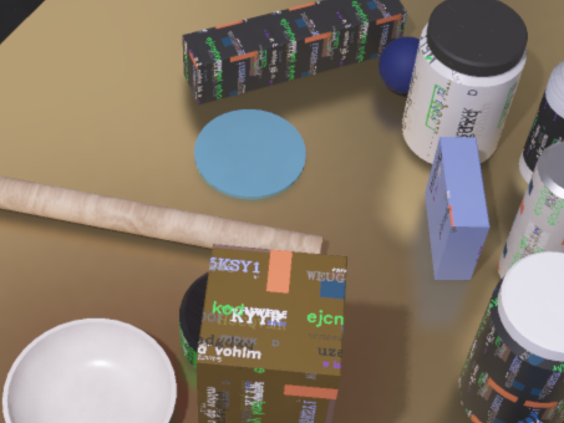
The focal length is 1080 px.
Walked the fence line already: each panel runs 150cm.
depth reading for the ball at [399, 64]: 90.2cm
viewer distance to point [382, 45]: 95.1cm
